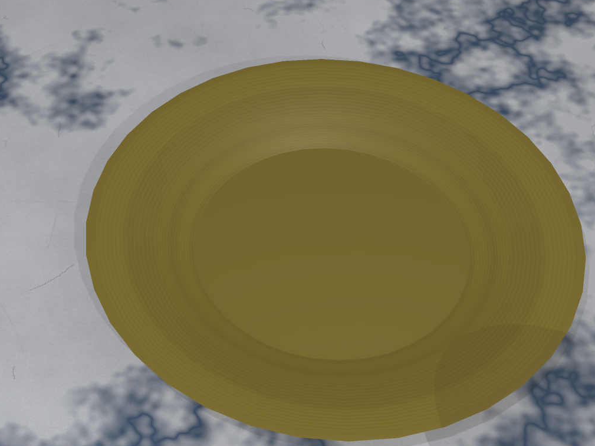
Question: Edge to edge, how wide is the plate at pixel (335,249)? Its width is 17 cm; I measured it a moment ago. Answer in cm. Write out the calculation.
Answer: True size = 17.0 cm, as given
There's nothing to calculate: the width is 17.0 cm.
